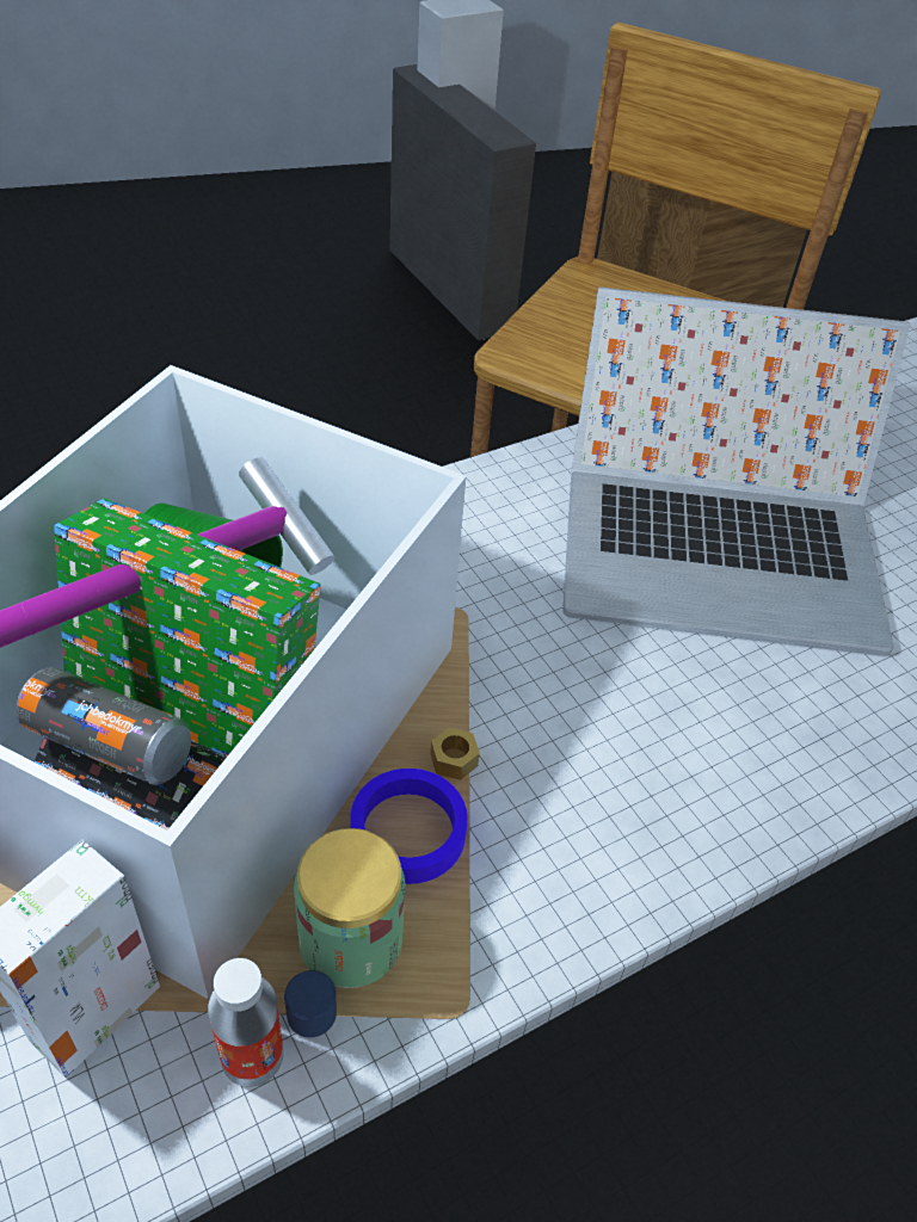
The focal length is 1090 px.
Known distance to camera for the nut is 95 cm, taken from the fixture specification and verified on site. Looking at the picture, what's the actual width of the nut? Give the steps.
Distance = 95.0 cm, as given
Edge pixels: (432, 748), (478, 759)
Span in the image = √((478 - 432)² + (759 - 748)²) = 47 px
Actual span = distance × span in the image / focal length = 95.0 × 47 / 1090 = 4.1 cm
